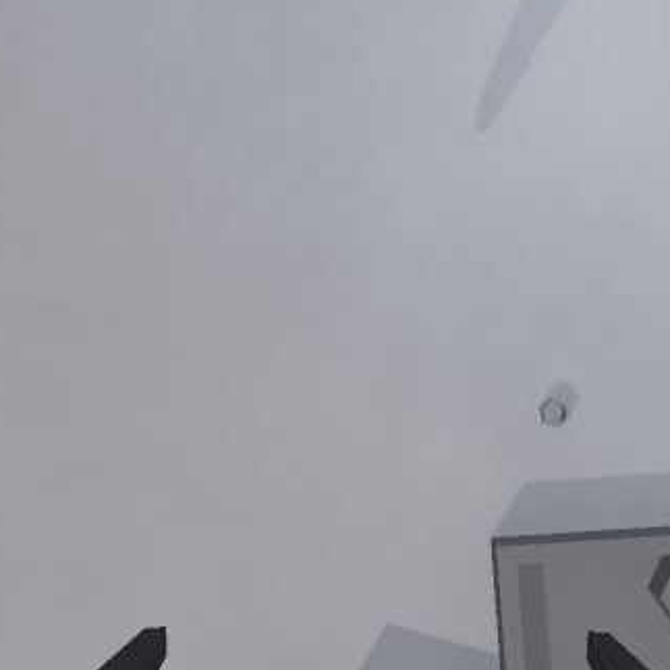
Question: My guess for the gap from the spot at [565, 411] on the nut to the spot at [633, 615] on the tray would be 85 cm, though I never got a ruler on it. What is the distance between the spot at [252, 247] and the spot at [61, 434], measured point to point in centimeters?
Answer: 10 cm

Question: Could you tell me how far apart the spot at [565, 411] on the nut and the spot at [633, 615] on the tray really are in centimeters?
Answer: 8 cm

